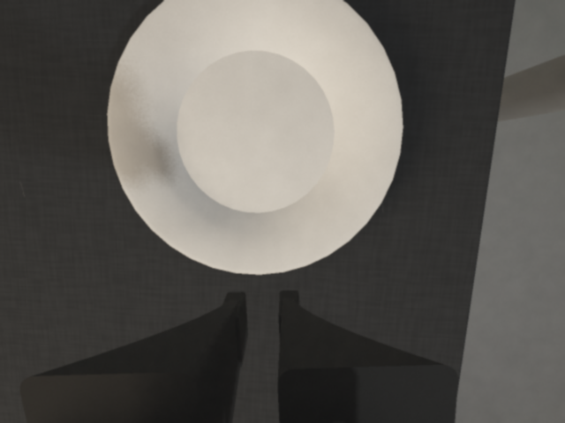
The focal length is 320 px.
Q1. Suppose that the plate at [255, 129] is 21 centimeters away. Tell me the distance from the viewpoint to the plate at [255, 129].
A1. 21 centimeters.

